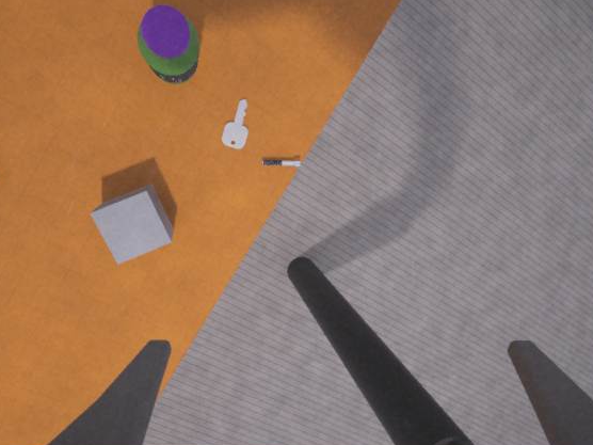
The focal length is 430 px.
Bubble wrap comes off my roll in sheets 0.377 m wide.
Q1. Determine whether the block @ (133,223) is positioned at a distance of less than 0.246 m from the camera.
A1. no

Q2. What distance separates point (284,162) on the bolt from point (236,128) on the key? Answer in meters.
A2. 0.058 m

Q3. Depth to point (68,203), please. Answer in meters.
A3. 0.411 m

